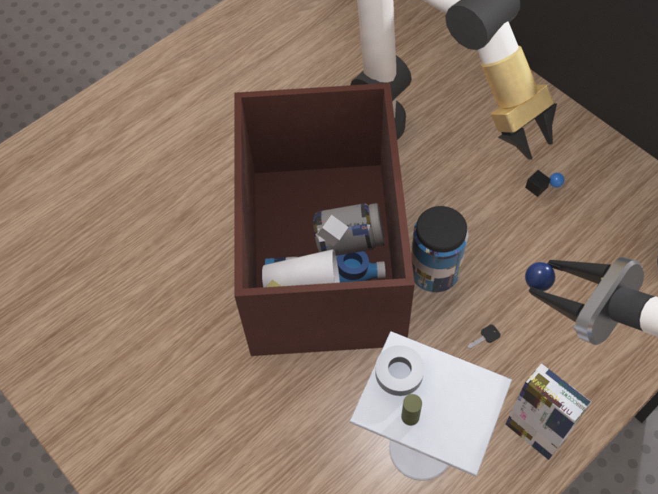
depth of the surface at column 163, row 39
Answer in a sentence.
Its depth is about 1.771 m.
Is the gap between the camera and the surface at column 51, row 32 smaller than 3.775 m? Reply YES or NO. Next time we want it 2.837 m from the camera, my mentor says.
YES
